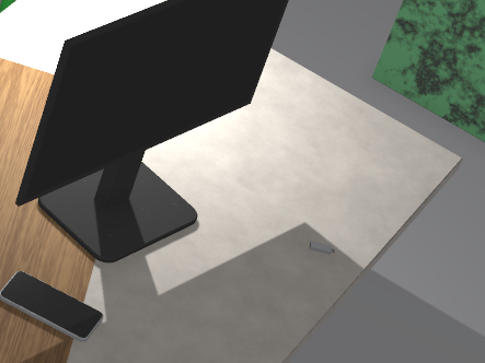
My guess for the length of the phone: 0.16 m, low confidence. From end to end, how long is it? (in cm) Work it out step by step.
Distance from the camera ≈ 378.1 cm
Edge pixels: (7, 283), (94, 328)
Size in the image = √((94 - 7)² + (328 - 283)²) = 98 px
Focal length ≈ 2560 px
True size = distance from the camera × size in the image / focal length = 378.1 × 98 / 2560 = 14.5 cm
